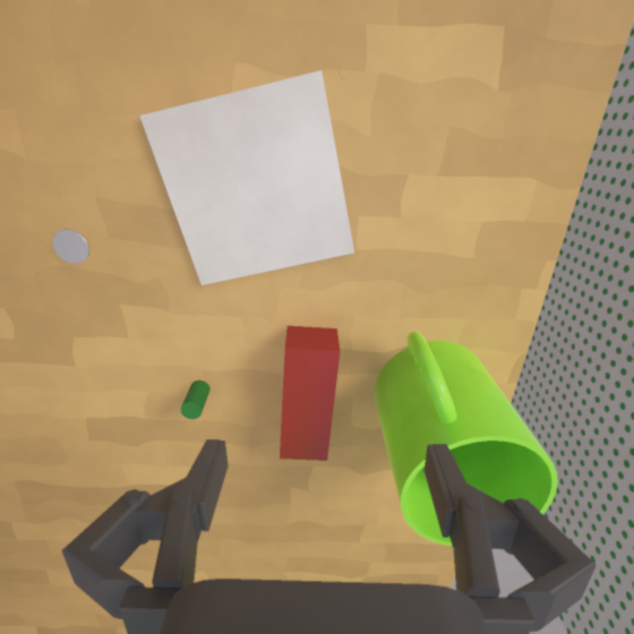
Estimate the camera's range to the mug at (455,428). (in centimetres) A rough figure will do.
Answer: 22cm
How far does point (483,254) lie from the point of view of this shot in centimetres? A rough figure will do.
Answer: 27cm
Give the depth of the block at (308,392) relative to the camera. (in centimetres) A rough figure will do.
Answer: 28cm
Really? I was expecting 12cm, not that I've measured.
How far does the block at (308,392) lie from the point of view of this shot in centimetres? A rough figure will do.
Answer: 28cm
